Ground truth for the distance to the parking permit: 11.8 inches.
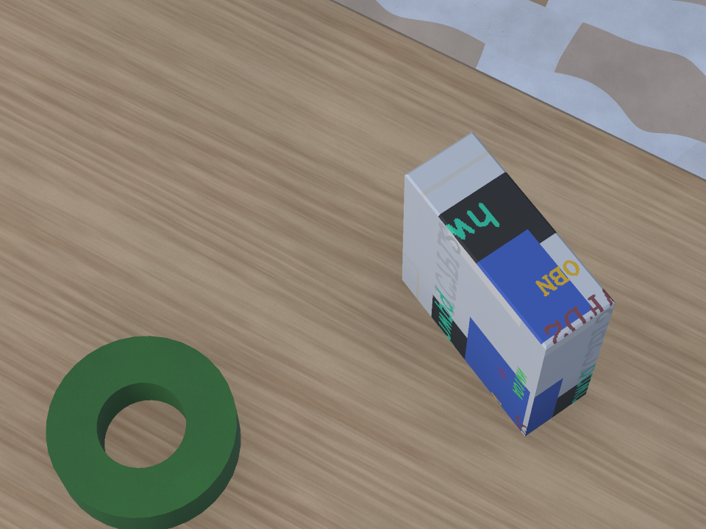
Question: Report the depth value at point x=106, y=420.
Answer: Approximately 24.4 inches.

